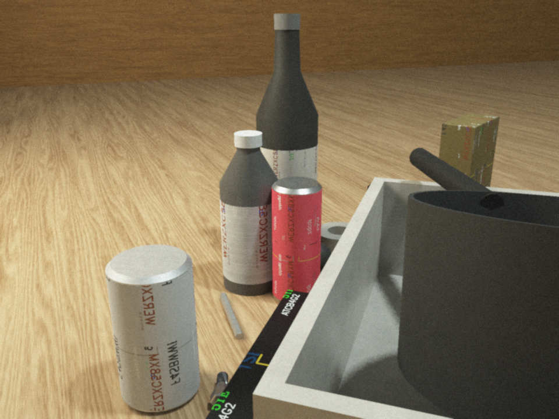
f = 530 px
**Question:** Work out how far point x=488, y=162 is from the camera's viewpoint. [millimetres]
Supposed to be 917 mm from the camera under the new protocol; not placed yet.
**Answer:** 662

